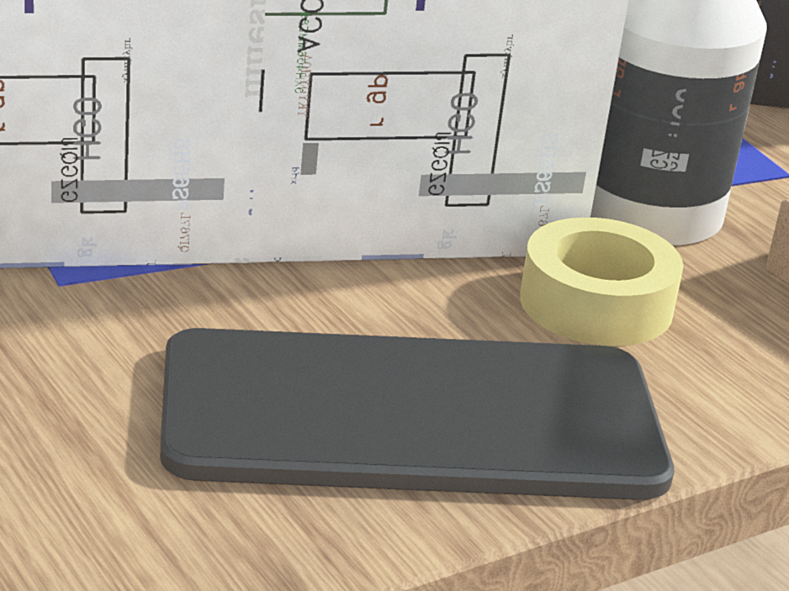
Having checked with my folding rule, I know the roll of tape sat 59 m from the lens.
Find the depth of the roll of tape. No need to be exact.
59 m can't be right. It looks like about 59 cm.

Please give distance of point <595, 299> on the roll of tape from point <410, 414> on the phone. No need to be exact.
8 cm

